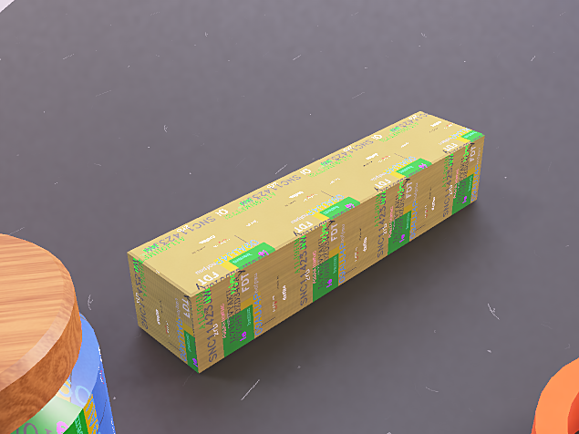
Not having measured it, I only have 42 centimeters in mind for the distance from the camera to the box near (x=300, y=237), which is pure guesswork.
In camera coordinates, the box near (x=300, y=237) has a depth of 32.2 centimeters.
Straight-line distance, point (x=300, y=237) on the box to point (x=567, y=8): 47.4 centimeters.
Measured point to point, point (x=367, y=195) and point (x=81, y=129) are 22.9 centimeters apart.
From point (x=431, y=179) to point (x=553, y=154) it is 12 centimeters.
